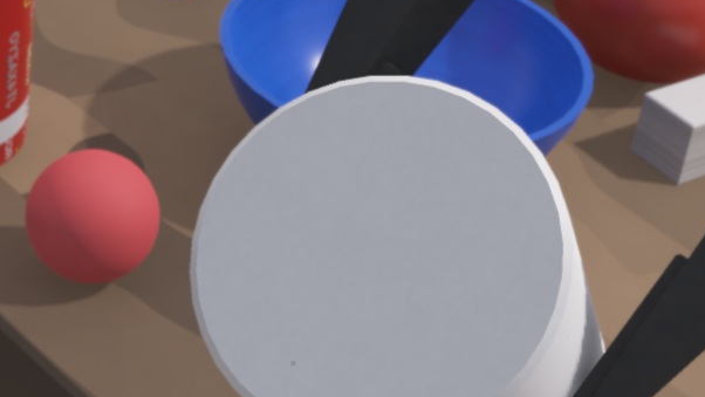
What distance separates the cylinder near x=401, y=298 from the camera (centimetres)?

22.5

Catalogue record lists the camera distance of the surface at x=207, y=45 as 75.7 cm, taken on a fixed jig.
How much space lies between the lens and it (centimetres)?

75.7

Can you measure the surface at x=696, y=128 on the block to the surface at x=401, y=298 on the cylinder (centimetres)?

49.8

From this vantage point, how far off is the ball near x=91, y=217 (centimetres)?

60.5

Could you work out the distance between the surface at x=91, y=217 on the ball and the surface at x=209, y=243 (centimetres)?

37.9

